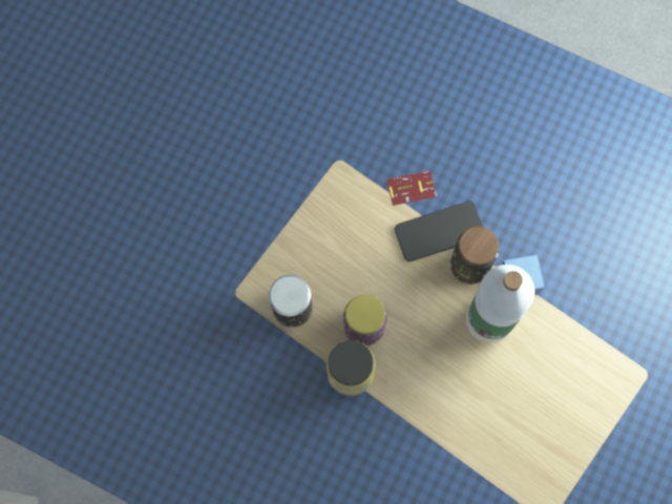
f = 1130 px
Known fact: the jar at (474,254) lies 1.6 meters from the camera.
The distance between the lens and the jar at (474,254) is 1.6 meters.
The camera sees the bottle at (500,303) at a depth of 1.48 meters.
